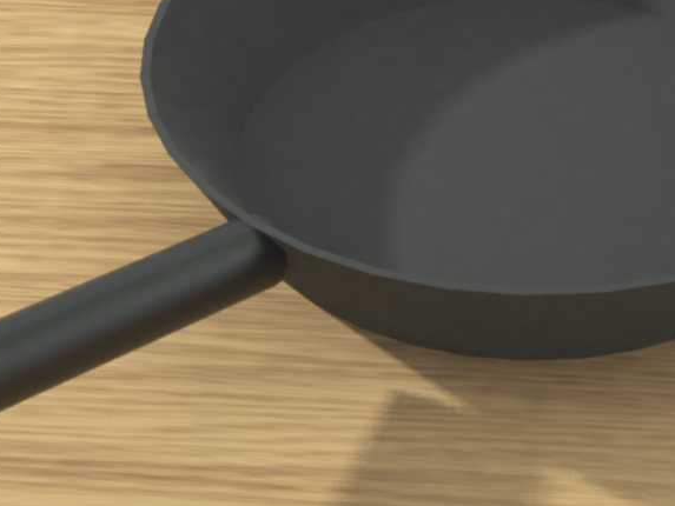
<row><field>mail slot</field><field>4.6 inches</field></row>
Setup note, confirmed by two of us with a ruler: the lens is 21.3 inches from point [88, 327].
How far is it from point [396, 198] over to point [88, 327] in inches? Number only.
5.8
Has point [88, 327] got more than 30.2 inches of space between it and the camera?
No.
